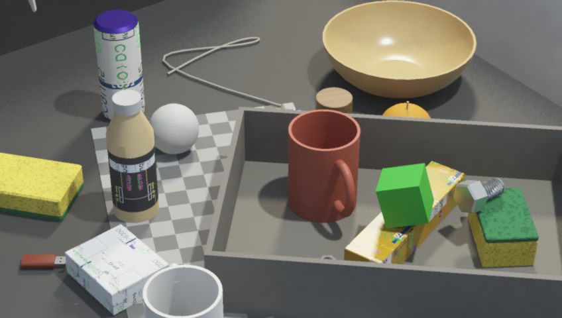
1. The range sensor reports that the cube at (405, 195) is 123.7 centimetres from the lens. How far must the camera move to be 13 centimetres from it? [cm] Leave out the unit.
110.7
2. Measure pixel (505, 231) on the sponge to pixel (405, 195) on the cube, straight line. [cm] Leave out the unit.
11.5
